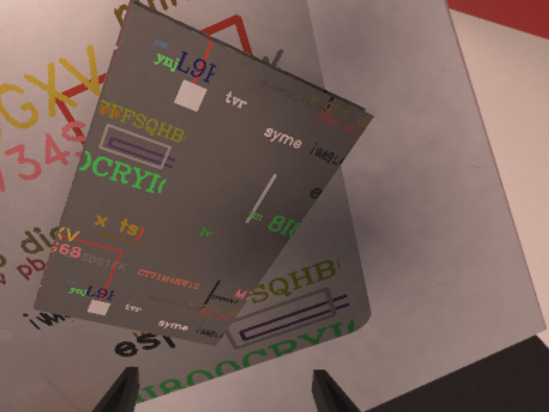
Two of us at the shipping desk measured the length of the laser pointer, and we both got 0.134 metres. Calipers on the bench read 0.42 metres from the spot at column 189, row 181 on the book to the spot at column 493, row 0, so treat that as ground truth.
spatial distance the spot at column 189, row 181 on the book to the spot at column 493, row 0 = 0.42 metres.
